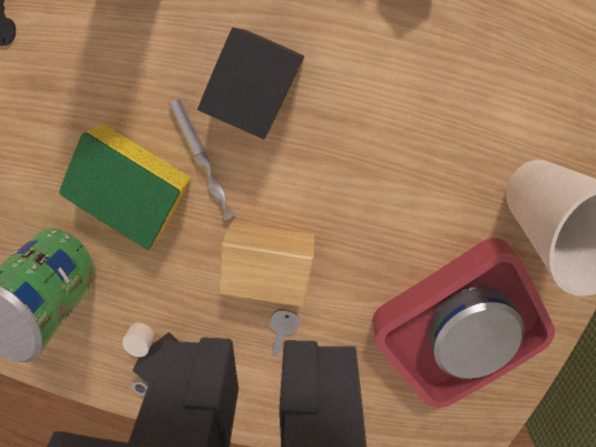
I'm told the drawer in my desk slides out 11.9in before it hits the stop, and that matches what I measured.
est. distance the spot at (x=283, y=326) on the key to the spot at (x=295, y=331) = 0.6in
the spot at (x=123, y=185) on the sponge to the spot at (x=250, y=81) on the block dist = 4.9in
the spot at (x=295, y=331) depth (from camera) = 15.8in
